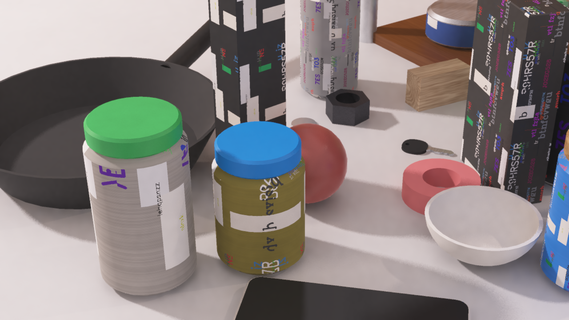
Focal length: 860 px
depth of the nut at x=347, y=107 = 83.2 cm
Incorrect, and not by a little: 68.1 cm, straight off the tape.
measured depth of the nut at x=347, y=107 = 68.1 cm
